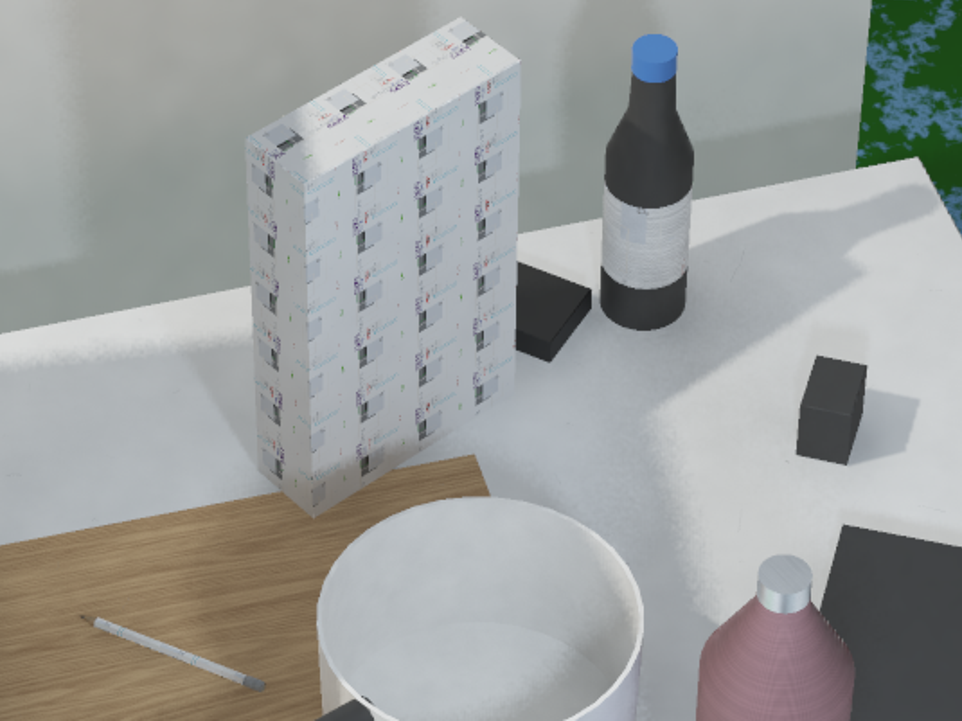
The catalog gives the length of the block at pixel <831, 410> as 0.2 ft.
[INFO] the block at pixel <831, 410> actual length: 0.2 ft.
